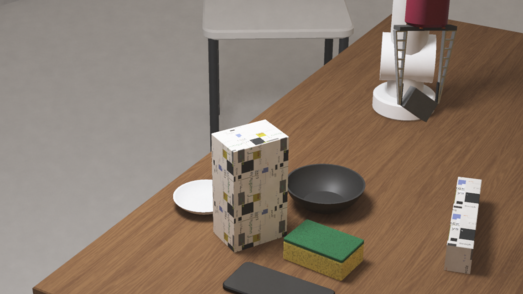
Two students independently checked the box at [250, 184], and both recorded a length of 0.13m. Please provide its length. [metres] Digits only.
0.13
